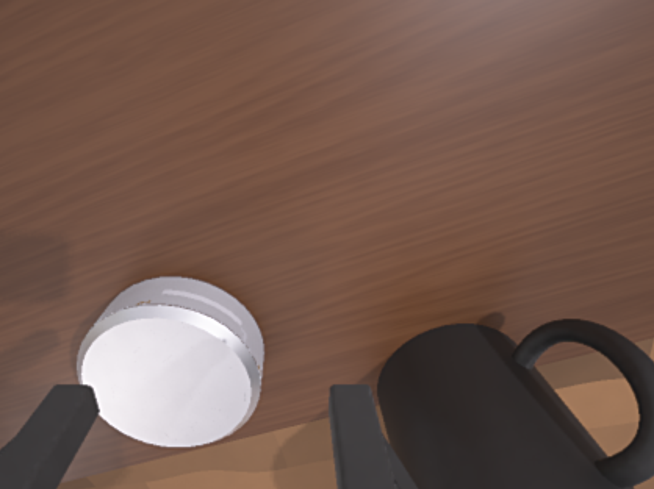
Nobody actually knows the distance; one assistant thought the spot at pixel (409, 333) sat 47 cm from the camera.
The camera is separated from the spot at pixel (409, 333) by 22 cm.
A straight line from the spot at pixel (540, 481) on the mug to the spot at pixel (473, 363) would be 6 cm long.
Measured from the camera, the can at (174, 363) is 17 cm away.
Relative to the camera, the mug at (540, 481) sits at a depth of 13 cm.
